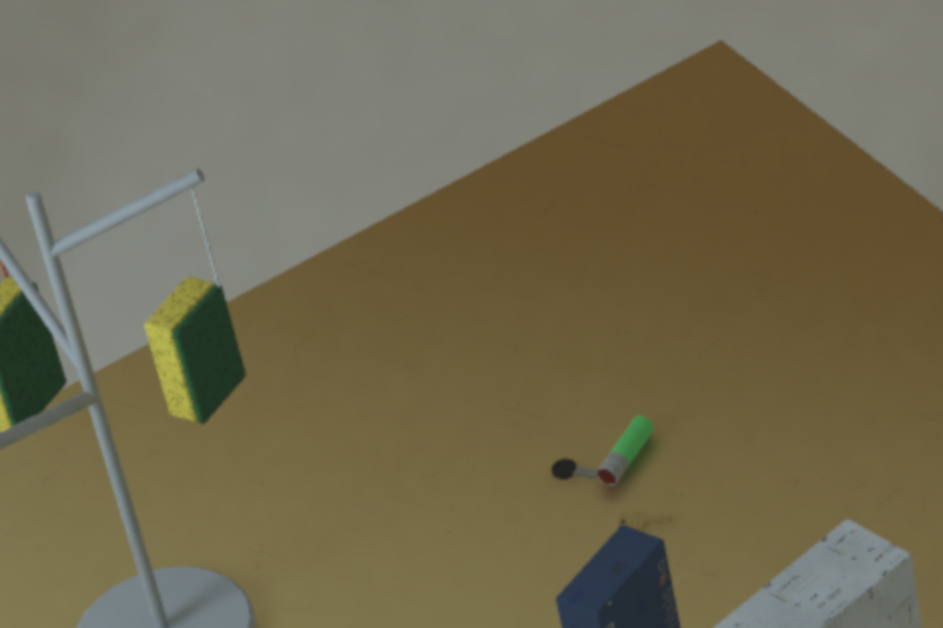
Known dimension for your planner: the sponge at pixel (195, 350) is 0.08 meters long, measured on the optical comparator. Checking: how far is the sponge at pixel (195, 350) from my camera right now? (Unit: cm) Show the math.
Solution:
Actual span = 8.0 cm (your figure)
Edge pixels: (178, 288), (212, 411)
Span in pixels = sqrt((212 - 178)^2 + (411 - 288)^2) = 128 px
Focal length ≈ 4530 px
Distance = focal length * actual span / span in pixels = 4530 * 8.0 / 128 = 283.1 cm
